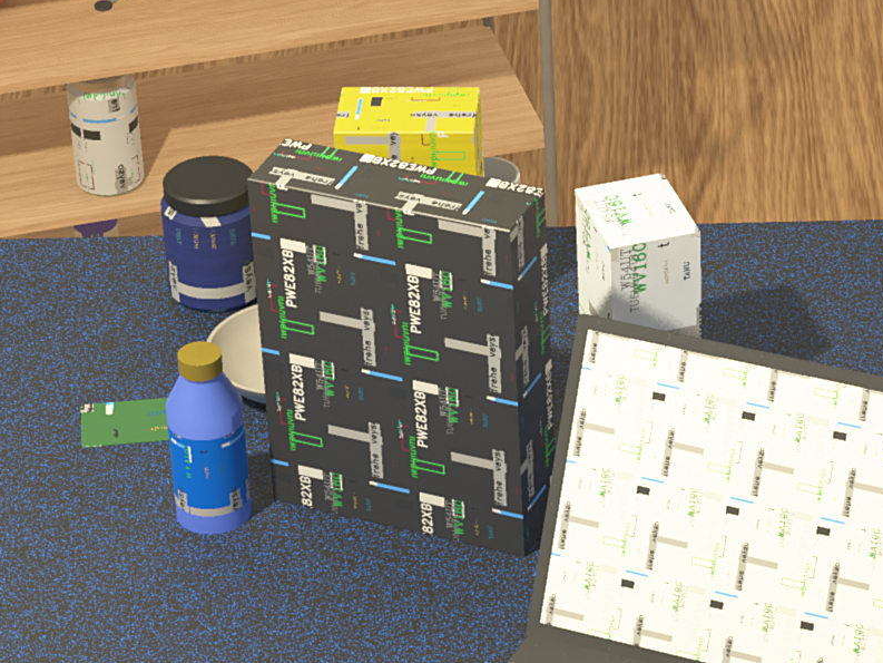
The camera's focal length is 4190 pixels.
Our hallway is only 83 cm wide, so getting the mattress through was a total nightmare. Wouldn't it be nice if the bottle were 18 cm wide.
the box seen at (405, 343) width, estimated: 20 cm
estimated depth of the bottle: 286 cm
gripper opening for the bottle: 5 cm
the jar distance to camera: 309 cm
